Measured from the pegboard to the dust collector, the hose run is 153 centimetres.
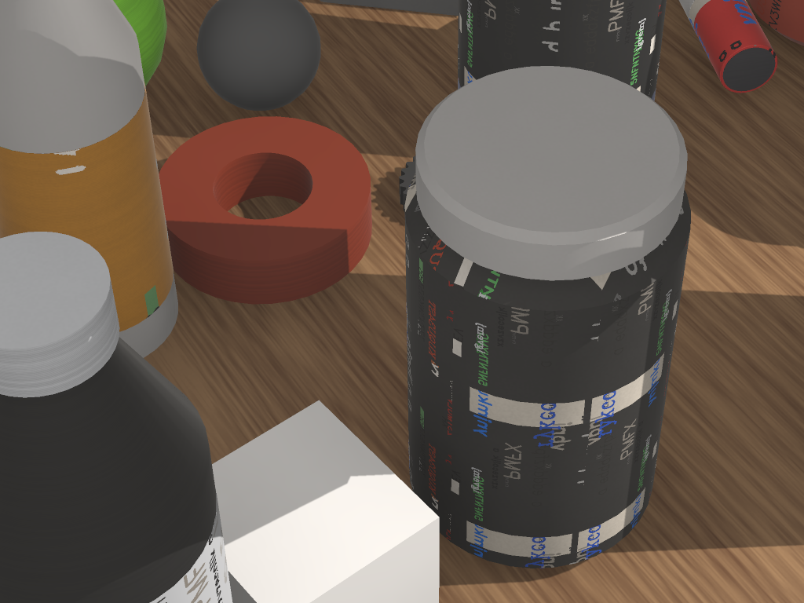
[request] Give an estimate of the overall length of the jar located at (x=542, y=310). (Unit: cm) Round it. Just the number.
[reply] 13
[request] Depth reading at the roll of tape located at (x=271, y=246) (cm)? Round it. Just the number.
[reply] 53
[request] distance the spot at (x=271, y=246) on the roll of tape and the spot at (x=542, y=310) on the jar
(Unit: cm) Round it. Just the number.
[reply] 16
